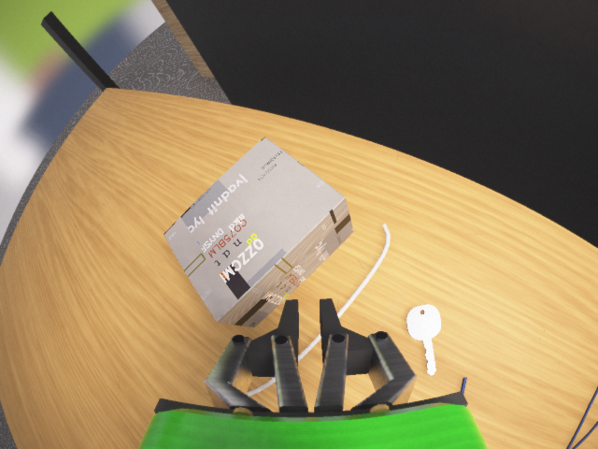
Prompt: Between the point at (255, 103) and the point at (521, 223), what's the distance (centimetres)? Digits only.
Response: 97.3

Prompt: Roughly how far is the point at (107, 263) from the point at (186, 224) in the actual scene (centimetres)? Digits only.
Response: 20.1

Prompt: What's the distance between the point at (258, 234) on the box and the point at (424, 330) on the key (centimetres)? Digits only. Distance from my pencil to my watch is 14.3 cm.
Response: 14.3

